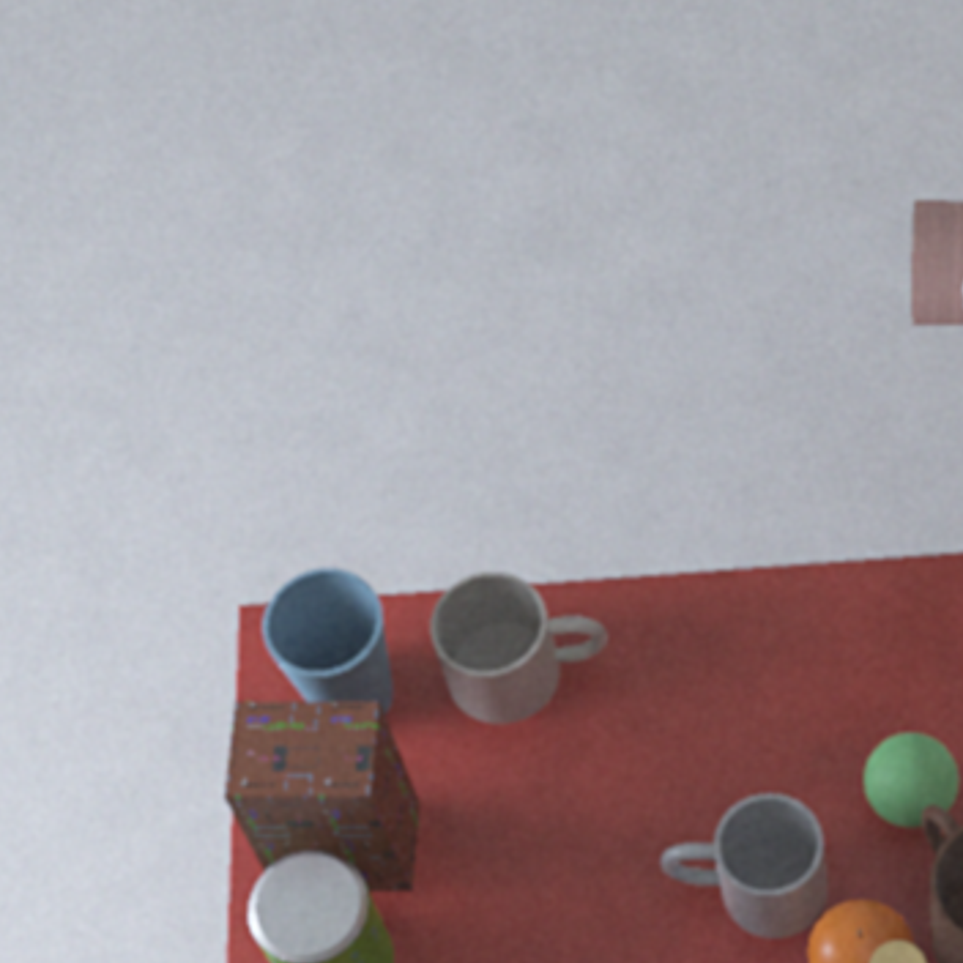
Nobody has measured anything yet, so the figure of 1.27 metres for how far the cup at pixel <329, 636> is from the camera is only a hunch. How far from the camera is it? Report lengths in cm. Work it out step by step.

Physical size ~ 7.9 cm
Opposite edges: (272, 652), (385, 635)
Size in the image = sqrt((385 - 272)**2 + (652 - 635)**2) = 114 px
Focal length ~ 3070 px
Distance = focal length * physical size / size in the image = 3070 * 7.9 / 114 = 212.7 cm
